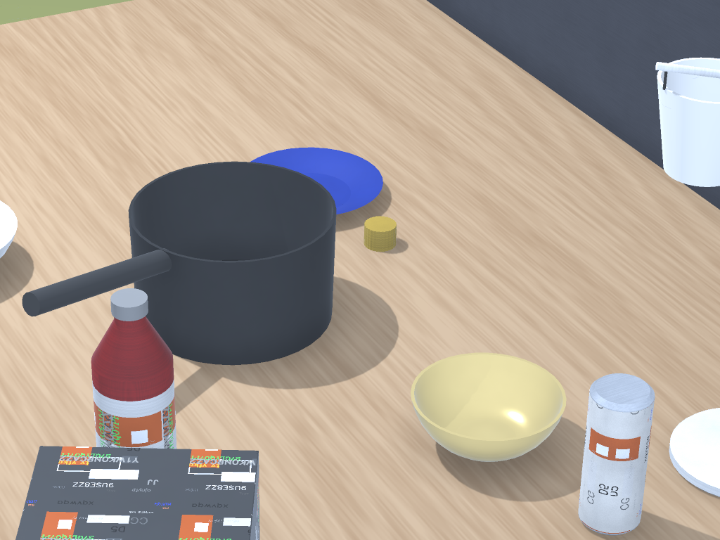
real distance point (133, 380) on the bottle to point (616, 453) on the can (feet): 1.3
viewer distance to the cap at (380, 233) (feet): 6.7
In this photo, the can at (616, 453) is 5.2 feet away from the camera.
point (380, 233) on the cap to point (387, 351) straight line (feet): 0.6
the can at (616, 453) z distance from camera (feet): 5.2
